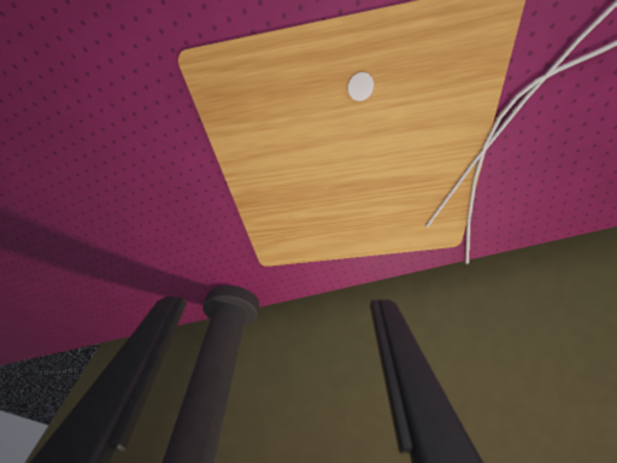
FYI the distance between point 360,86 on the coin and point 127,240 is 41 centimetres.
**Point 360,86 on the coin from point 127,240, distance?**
41 centimetres

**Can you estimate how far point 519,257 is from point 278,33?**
77.3 centimetres

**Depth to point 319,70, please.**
26.8 centimetres

